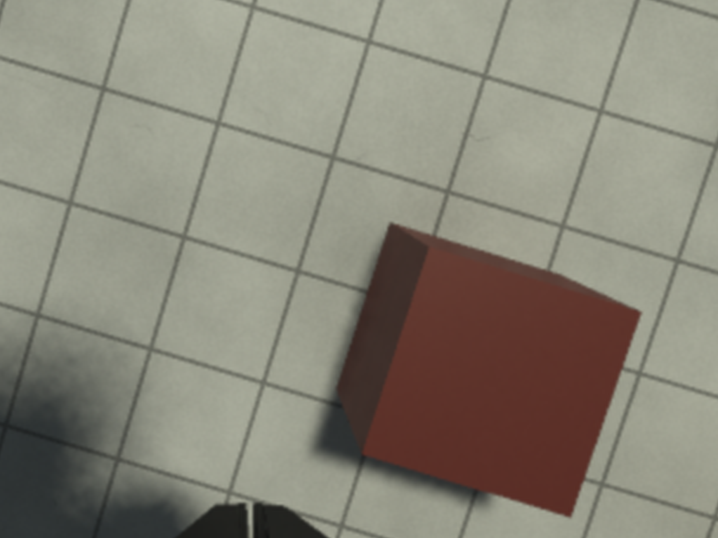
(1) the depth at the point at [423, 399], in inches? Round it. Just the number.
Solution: 7
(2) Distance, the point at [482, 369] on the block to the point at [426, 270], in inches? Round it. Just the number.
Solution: 1
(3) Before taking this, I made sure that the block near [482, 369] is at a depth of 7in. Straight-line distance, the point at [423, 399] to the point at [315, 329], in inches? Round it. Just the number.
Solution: 2
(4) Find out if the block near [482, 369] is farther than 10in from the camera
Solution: No
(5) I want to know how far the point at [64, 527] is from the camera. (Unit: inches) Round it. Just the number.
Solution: 8
